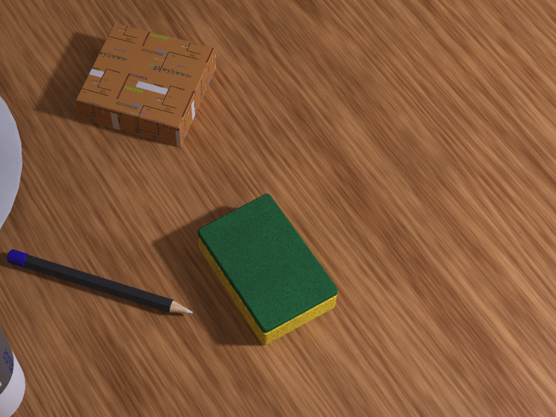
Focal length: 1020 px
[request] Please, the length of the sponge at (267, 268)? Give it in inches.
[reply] Around 3.8 inches, longest side.
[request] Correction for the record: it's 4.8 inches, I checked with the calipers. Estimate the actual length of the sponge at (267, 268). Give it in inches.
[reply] 4.8 inches end to end.
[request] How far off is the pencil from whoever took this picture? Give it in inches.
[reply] Depth: 36.9 inches.
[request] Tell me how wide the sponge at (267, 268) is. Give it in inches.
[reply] 3.2 inches
